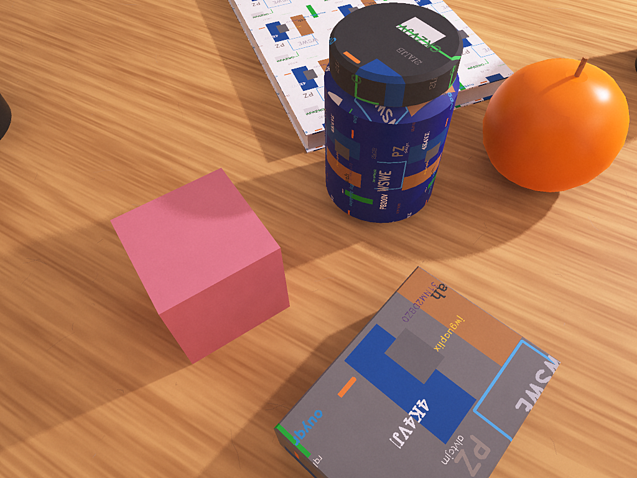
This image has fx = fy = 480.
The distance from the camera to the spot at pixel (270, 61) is 32.2 centimetres.
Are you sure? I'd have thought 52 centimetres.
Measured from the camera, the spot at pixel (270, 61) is 32.2 centimetres away.
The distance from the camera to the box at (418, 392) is 18.3 centimetres.
